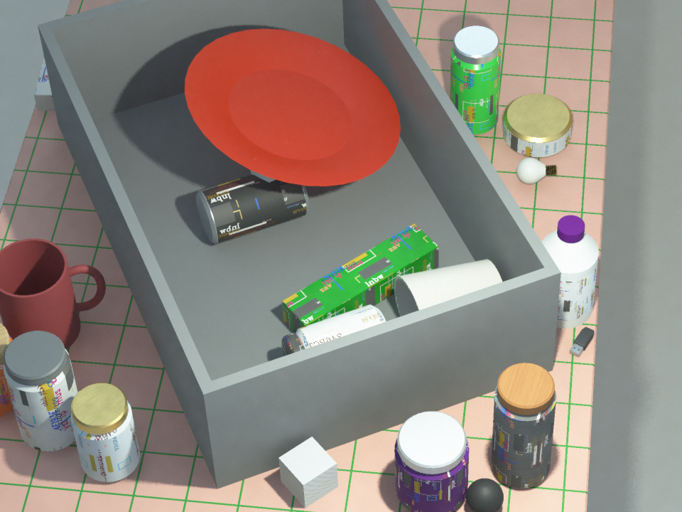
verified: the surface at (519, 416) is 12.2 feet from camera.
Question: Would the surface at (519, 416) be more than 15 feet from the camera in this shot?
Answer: nope

